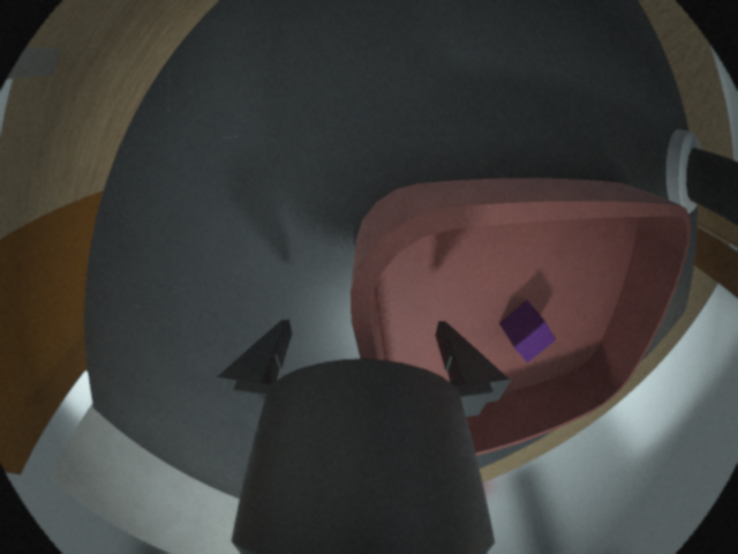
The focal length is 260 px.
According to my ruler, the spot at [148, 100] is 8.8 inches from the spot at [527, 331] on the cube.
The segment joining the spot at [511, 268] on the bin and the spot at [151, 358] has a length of 10.4 inches.
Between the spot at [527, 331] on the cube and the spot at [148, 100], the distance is 8.8 inches.
